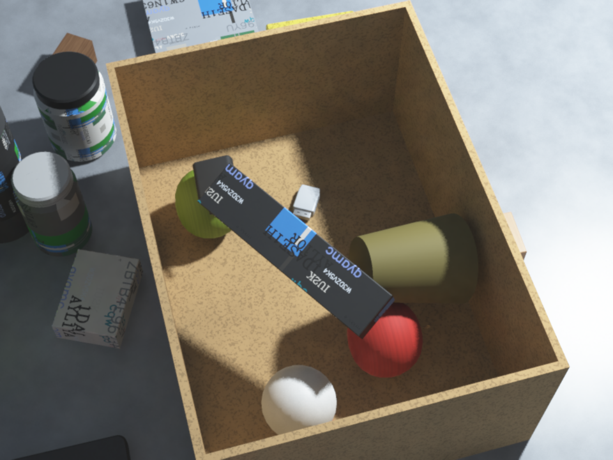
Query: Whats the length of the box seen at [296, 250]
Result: roughly 7.4 in
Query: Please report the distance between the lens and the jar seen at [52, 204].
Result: roughly 38.5 in
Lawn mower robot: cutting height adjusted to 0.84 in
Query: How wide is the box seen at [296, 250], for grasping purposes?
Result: roughly 1.7 in
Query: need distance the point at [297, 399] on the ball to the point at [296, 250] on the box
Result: roughly 5 in
